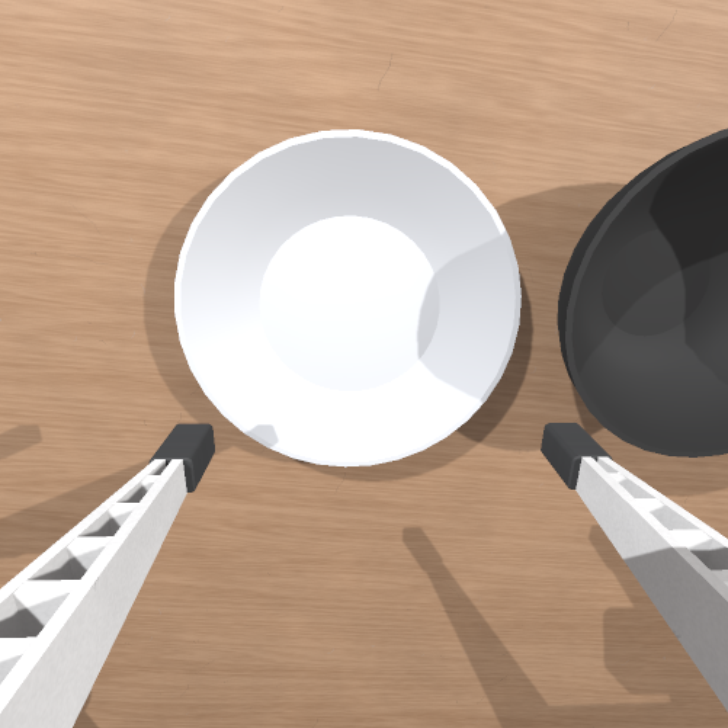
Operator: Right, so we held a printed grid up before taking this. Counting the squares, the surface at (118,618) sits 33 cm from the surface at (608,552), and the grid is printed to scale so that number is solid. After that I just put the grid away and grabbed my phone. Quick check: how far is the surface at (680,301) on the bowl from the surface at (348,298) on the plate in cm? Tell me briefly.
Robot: I get 18.6 cm.
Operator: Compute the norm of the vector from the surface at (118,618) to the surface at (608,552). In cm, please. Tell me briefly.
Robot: It comes to 33 cm.
